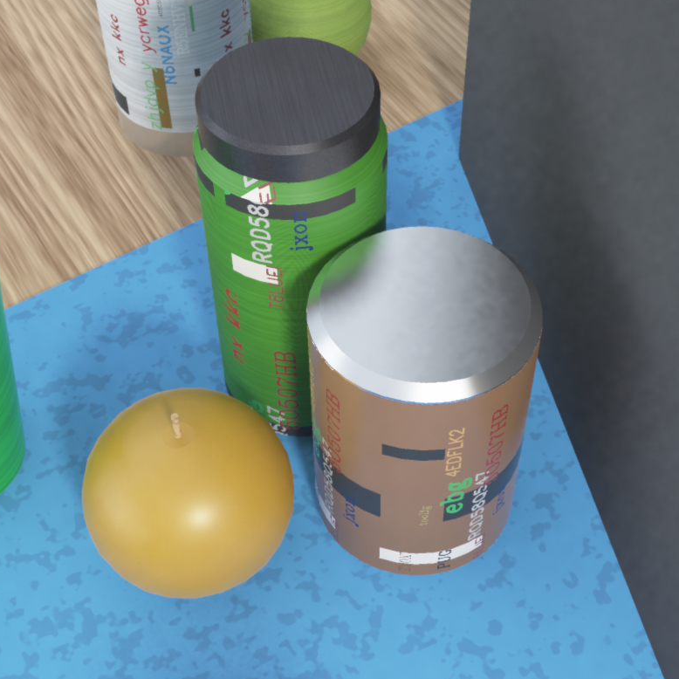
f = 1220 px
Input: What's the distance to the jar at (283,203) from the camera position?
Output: 0.381 m
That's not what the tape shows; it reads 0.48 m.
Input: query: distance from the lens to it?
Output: 0.48 m
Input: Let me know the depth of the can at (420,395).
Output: 0.451 m
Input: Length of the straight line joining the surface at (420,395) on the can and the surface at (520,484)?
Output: 0.155 m
